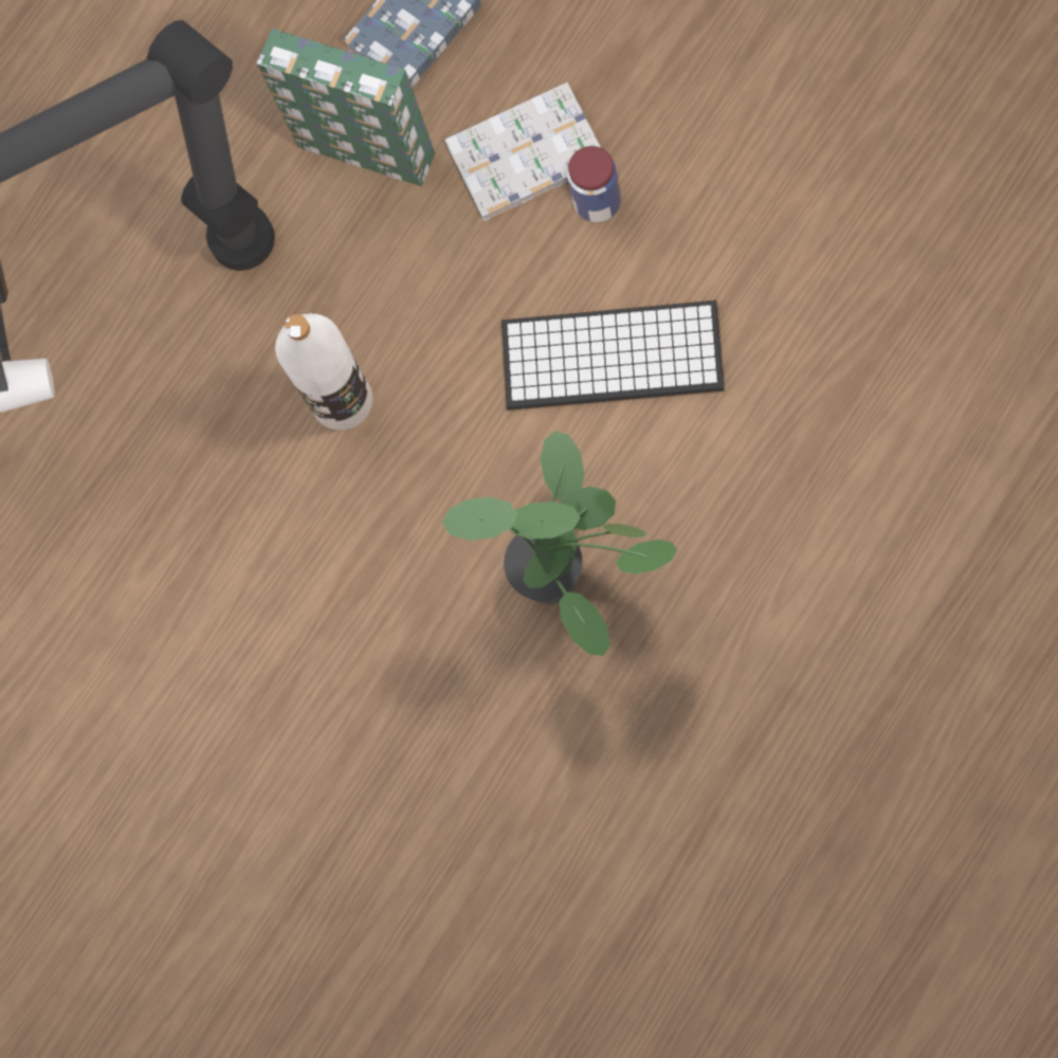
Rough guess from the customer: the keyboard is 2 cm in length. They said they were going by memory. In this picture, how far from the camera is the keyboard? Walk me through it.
Actual span ~ 30.0 cm
Edges: (503, 364), (719, 345)
Span in the image = sqrt((719 - 503)**2 + (364 - 345)**2) = 217 px
Focal length ~ 2270 px
Depth = focal length * actual span / span in the image = 2270 * 30.0 / 217 = 313.8 cm
